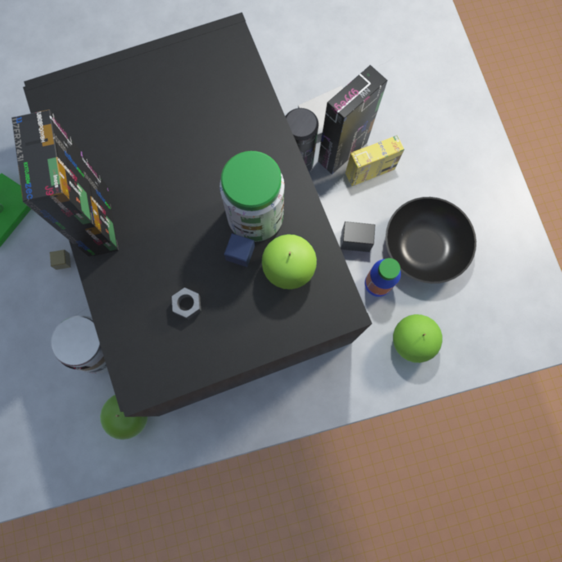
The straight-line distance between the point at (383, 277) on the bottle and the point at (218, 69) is 0.372 metres.
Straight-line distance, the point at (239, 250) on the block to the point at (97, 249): 0.175 metres.
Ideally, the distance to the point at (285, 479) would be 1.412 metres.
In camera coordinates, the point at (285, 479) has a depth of 1.542 metres.
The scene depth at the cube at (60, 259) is 0.877 metres.
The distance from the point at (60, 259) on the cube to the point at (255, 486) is 0.936 metres.
